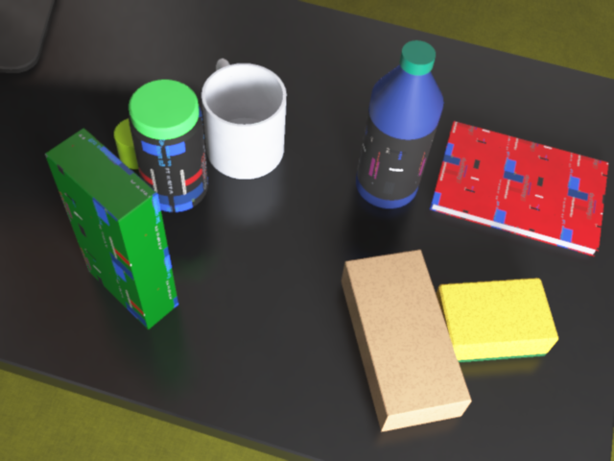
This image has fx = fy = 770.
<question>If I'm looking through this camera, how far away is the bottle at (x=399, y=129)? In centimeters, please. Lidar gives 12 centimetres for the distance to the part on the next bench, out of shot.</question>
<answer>The camera is 71.5 centimetres from the bottle at (x=399, y=129).</answer>
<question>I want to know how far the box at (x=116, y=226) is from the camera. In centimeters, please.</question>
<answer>The depth is 58.4 centimetres.</answer>
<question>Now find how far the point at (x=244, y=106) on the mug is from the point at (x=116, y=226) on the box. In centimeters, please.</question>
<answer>The distance is about 31.6 centimetres.</answer>
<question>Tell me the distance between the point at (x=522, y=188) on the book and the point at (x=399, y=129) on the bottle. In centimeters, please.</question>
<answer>Somewhere around 19.7 centimetres.</answer>
